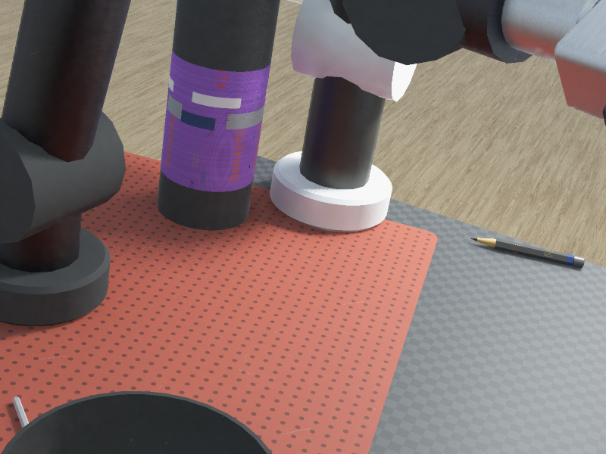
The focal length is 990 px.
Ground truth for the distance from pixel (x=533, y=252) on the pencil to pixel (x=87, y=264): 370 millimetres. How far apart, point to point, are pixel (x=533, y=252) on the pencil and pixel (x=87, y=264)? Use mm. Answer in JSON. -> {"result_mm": 370}
